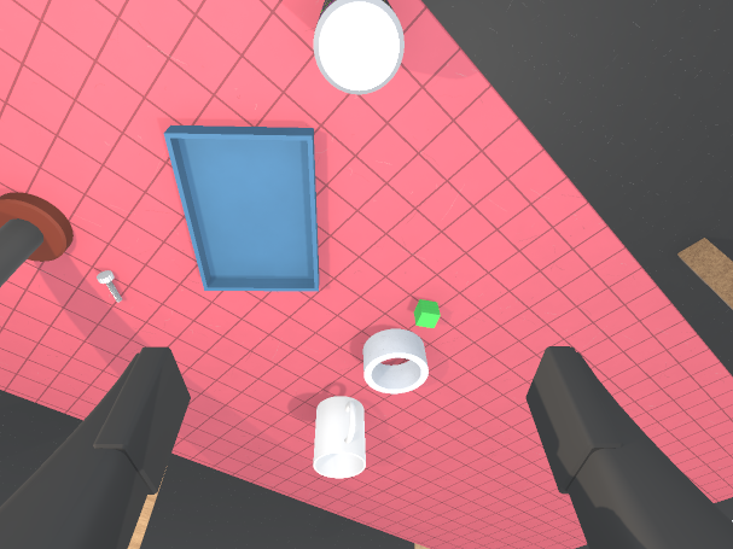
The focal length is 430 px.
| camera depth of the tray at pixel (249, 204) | 516 mm |
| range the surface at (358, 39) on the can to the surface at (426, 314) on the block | 390 mm |
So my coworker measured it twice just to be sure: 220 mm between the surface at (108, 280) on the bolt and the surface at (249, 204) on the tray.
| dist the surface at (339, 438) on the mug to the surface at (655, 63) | 1332 mm |
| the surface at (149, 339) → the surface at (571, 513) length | 1064 mm |
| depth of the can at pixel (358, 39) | 293 mm |
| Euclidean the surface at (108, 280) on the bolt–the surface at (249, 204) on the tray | 220 mm |
